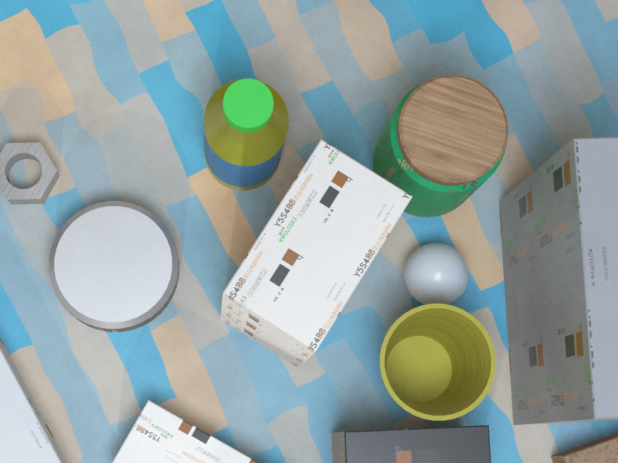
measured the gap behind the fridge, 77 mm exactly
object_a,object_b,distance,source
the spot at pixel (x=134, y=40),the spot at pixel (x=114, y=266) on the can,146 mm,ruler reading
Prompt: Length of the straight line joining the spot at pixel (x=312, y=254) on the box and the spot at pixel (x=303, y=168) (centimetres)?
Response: The spot at pixel (x=312, y=254) on the box and the spot at pixel (x=303, y=168) are 4.4 centimeters apart.

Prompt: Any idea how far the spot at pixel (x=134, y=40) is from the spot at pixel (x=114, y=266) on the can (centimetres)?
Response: The straight-line distance between the spot at pixel (x=114, y=266) on the can and the spot at pixel (x=134, y=40) is 14.6 centimeters.

